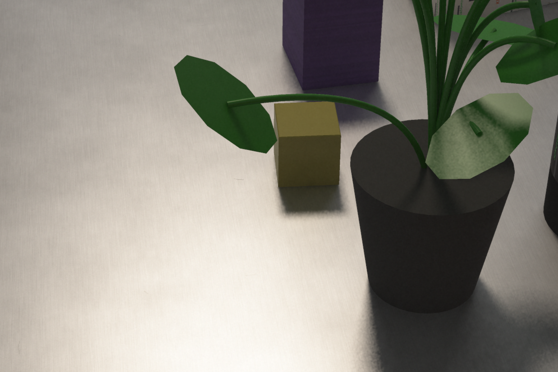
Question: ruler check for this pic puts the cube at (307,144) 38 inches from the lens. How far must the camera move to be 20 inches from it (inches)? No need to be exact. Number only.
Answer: 18

